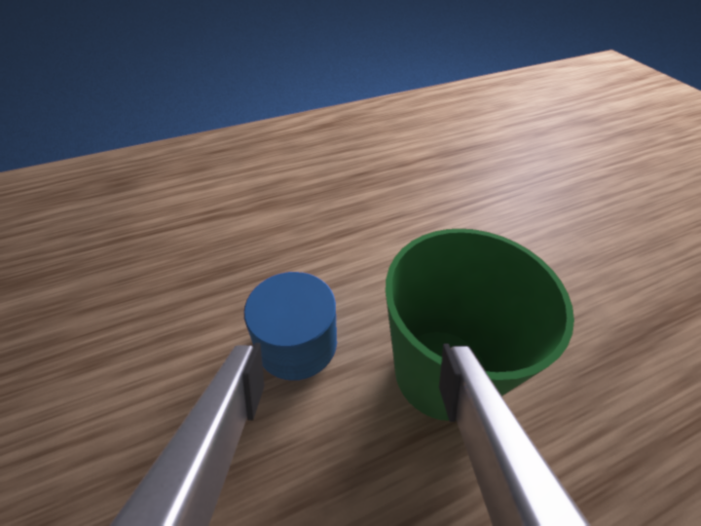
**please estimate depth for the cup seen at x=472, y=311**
approx. 22.9 cm

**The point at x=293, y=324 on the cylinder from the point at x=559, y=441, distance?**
approx. 15.8 cm

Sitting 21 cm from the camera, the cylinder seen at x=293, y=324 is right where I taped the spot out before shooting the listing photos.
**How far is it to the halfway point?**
10.5 cm

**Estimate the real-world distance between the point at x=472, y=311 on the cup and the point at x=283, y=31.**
approx. 247.5 cm

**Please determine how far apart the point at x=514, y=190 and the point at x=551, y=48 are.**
approx. 228.8 cm

